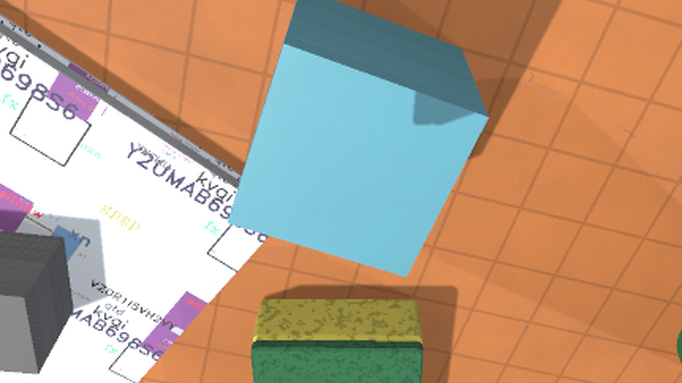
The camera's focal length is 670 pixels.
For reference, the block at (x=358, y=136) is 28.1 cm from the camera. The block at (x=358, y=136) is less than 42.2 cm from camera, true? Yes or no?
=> yes
